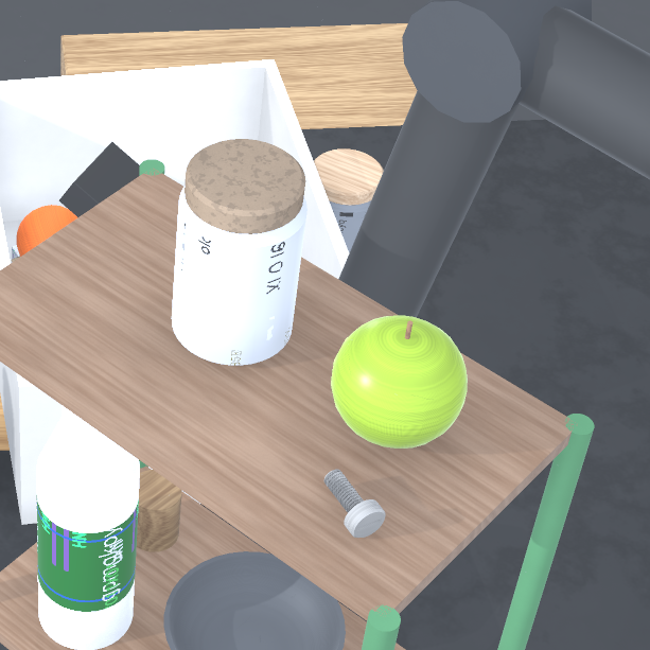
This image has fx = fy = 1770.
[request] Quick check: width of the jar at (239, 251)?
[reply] ~6.2 centimeters
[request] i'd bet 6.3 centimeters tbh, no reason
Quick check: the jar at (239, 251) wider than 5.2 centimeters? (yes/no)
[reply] yes
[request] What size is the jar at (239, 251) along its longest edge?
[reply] ~11.6 centimeters
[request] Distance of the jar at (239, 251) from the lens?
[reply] ~85.7 centimeters
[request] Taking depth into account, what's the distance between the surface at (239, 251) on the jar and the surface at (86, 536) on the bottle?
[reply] ~24.1 centimeters
